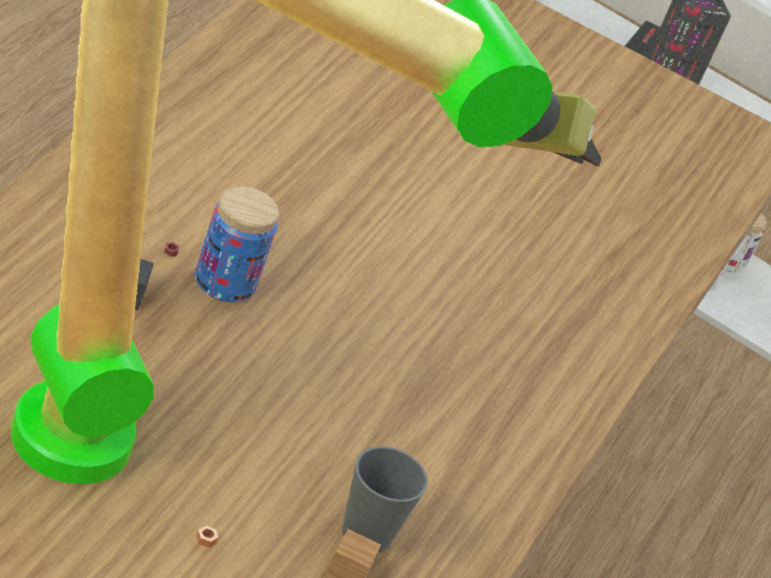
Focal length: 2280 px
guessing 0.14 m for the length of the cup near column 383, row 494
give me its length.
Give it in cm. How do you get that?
Distance from the camera ≈ 242.2 cm
Edge pixels: (363, 536), (402, 450)
Apparent size = sqrt((402 - 363)^2 + (536 - 450)^2) = 94 px
True size = distance from the camera * apparent size / focal length = 242.2 * 94 / 2280 = 10.0 cm
